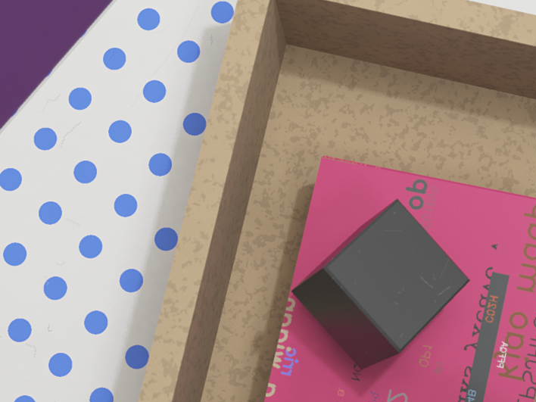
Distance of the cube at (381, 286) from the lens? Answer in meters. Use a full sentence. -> Seen from the camera, the cube at (381, 286) lies at a depth of 0.347 meters.
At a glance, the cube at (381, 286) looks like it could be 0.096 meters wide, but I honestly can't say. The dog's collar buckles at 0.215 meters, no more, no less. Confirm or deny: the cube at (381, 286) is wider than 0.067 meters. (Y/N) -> N
